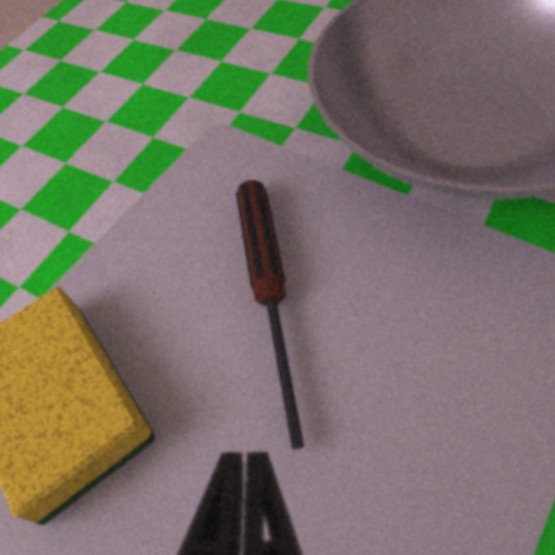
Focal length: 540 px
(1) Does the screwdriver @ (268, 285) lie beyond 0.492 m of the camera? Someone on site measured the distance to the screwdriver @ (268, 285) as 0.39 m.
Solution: Nope
